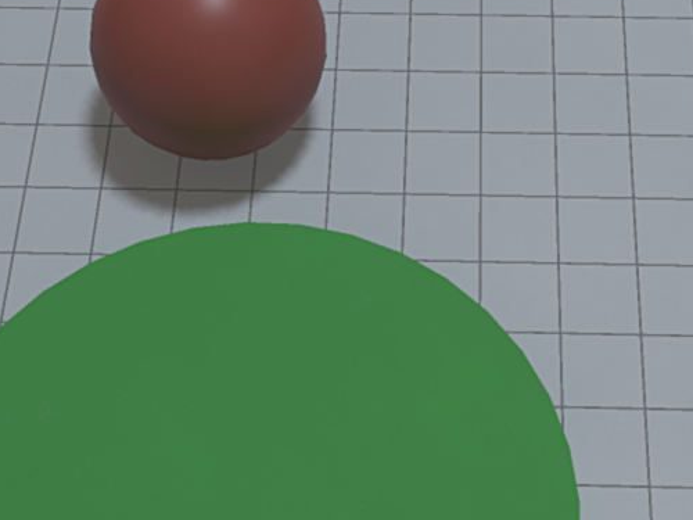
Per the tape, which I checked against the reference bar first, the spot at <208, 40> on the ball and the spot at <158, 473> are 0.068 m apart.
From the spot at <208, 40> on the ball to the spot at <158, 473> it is 0.068 m.
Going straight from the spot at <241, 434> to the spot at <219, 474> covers 0.007 m.
